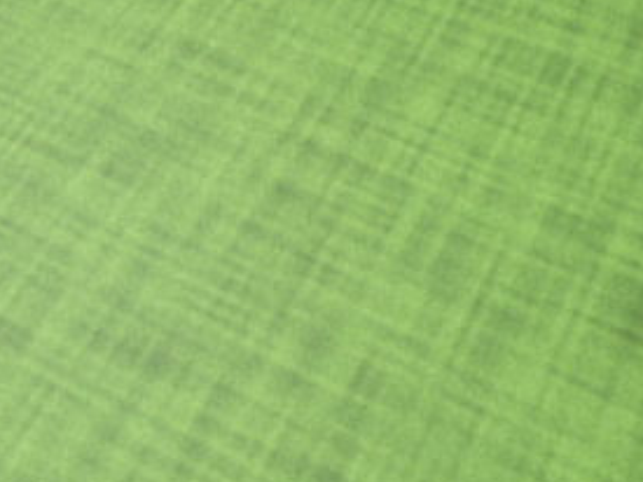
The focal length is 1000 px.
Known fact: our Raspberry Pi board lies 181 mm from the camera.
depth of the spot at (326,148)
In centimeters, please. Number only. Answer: 24.4
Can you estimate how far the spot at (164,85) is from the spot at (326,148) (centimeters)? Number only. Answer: 4.5
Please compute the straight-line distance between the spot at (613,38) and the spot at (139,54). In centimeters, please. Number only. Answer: 12.2
